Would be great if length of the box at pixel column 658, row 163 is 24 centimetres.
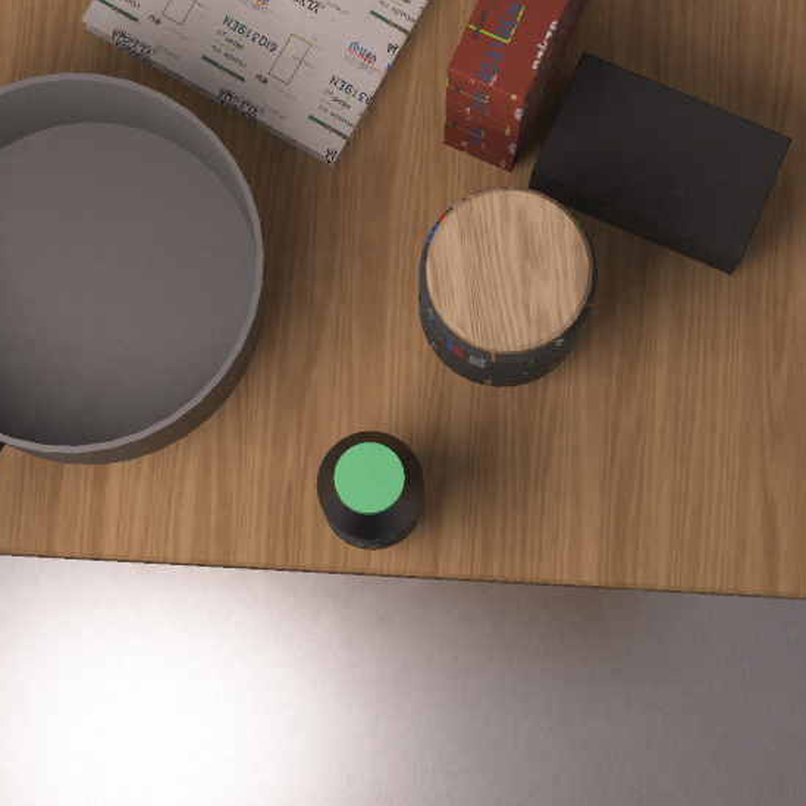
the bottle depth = 141 centimetres
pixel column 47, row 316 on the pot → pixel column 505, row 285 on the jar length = 24 centimetres
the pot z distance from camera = 155 centimetres
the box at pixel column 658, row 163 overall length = 10 centimetres
